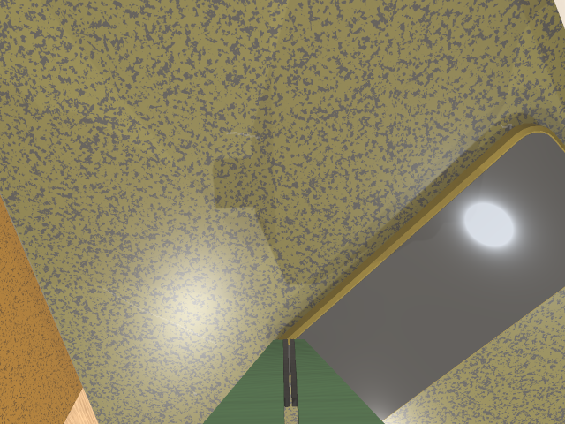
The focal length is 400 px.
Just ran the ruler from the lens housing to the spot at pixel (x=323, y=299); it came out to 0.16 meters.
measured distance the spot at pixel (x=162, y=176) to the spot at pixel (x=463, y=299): 0.12 meters
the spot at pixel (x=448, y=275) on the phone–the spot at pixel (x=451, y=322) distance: 0.023 meters
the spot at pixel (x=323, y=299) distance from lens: 0.16 meters
